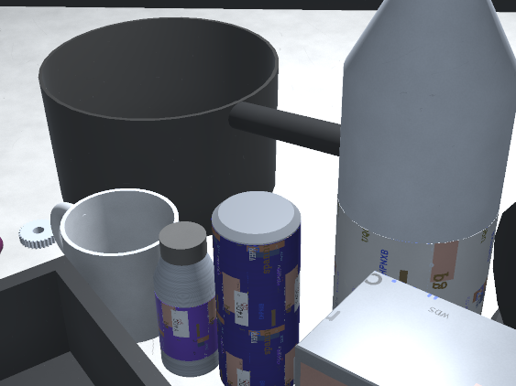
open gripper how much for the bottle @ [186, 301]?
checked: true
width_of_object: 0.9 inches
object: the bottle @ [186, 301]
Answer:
0.9 inches
